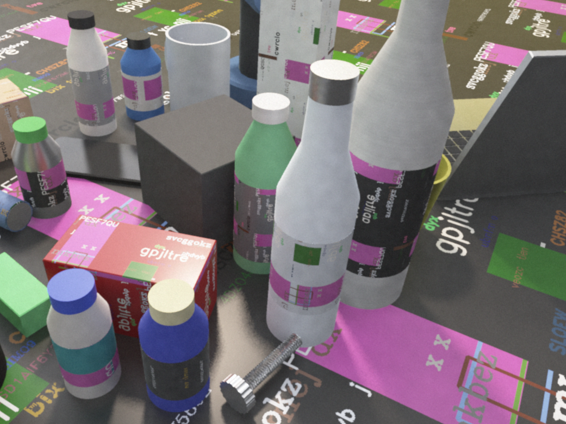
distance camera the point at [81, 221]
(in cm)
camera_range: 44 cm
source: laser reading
That's 44 centimeters.
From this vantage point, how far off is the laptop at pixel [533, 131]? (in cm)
The camera is 53.3 centimeters from the laptop at pixel [533, 131].
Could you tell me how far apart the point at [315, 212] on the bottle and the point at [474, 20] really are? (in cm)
It comes to 96.8 centimeters.
